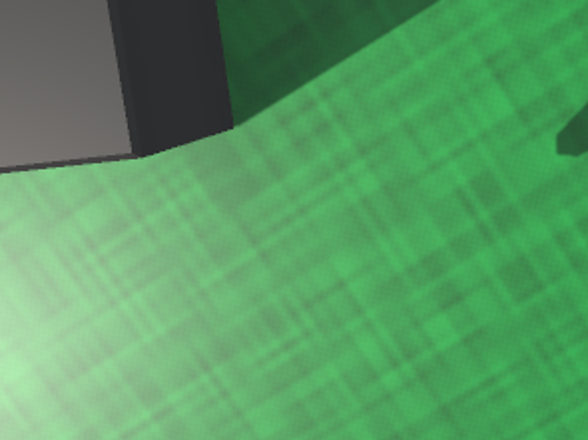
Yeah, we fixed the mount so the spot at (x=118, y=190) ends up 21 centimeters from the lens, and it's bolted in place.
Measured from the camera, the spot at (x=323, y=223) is 20.2 centimeters away.
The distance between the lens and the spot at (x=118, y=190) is 21 centimeters.
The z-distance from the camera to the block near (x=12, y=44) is 13.8 centimeters.
